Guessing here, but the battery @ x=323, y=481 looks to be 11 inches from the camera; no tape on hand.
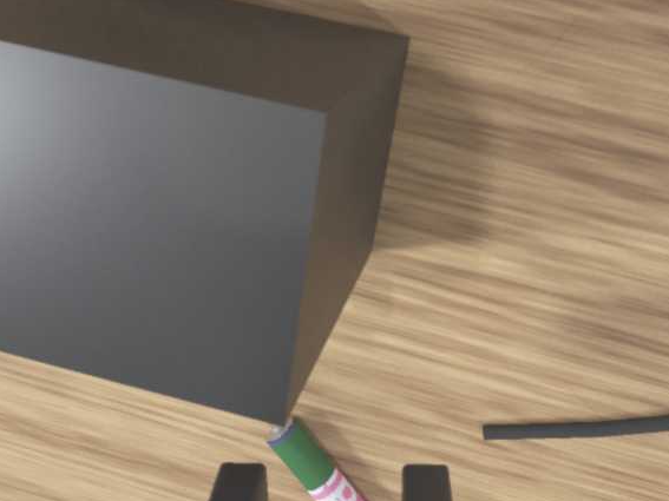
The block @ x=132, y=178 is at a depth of 4 inches.
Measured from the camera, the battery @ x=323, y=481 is 8 inches away.
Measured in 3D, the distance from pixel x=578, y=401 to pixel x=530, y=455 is 1 inch.
